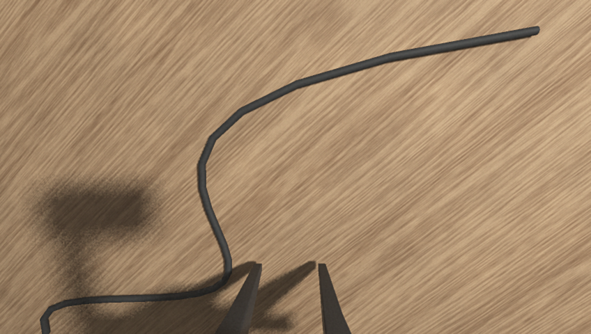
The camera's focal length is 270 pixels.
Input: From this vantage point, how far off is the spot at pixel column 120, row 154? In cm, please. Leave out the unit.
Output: 16.3
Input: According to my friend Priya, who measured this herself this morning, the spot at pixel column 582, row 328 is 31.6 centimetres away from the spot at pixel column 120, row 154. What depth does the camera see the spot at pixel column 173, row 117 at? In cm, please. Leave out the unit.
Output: 15.7
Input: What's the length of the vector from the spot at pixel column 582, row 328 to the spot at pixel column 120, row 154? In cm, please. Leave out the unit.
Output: 31.6
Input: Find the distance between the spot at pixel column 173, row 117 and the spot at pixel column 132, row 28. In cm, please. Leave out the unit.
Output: 5
